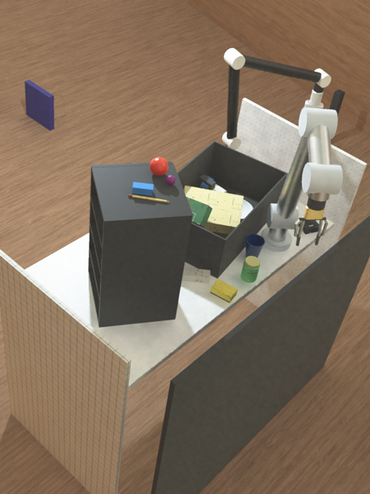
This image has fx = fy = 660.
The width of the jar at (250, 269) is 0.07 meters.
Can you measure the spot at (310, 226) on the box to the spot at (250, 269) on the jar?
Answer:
Approximately 0.51 meters
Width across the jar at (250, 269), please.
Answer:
0.07 meters
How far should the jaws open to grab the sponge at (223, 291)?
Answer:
Approximately 0.07 meters
